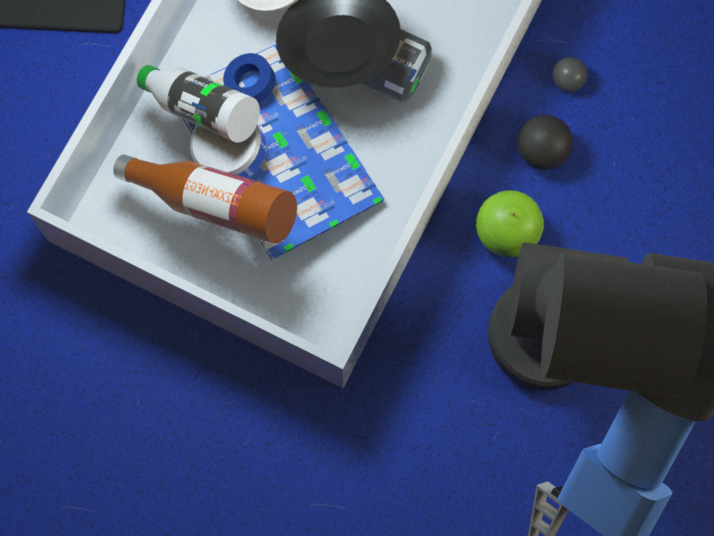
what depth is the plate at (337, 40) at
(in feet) 5.6
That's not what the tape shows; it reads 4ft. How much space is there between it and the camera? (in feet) 4
